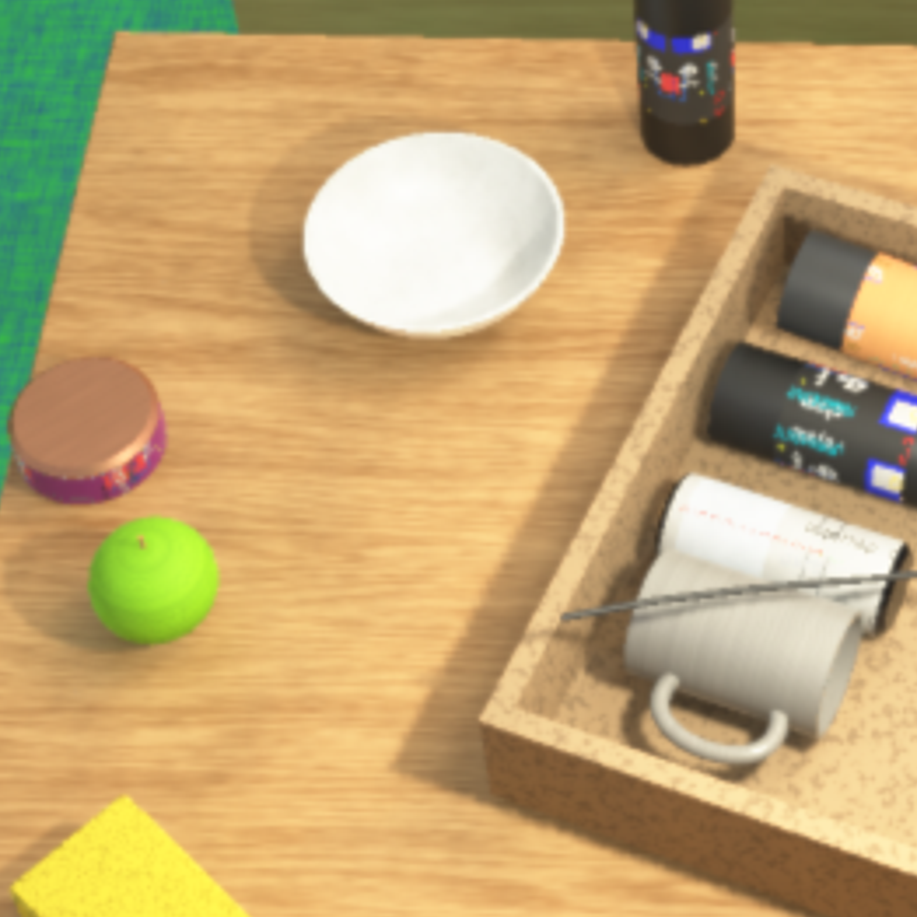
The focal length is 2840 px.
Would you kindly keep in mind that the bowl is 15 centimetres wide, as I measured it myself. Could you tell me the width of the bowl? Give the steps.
Physical size ≈ 15.0 cm, as given
No estimate is needed, so the answer is 15.0 cm.
